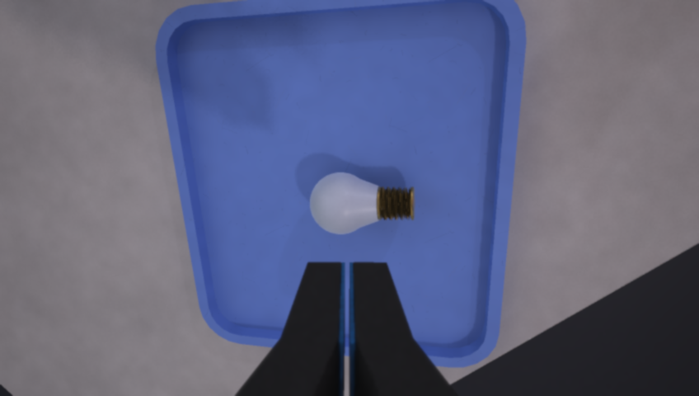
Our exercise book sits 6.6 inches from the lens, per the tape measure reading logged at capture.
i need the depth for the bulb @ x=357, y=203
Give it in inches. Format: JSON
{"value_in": 7}
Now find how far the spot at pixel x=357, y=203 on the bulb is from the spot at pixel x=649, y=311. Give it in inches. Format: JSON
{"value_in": 38.8}
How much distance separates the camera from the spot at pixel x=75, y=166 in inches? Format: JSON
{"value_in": 9.5}
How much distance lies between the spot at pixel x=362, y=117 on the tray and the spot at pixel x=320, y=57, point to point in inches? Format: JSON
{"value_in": 1.4}
